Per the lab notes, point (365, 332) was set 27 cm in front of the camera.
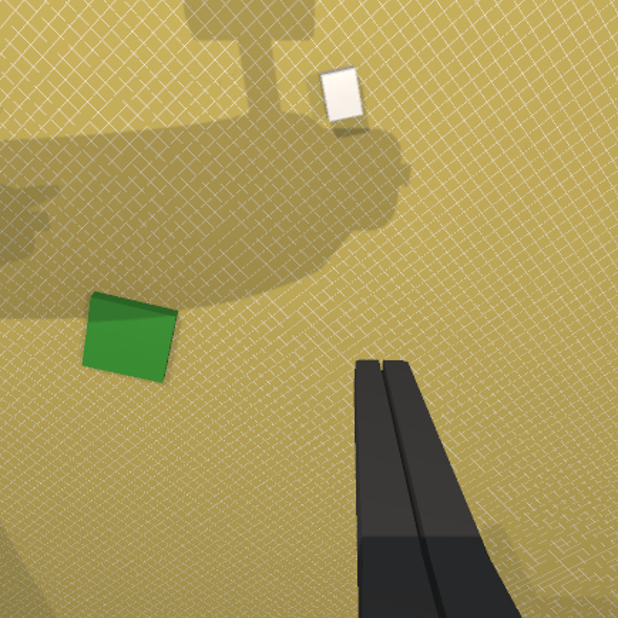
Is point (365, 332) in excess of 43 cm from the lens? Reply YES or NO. NO.
